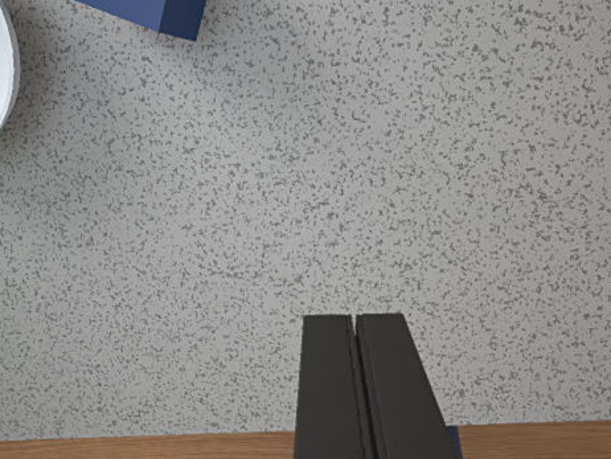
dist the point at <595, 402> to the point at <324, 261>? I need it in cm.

21.3 cm

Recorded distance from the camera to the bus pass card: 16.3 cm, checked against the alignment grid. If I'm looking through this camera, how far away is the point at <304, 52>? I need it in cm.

31.5 cm

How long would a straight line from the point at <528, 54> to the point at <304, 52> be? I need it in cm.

13.3 cm

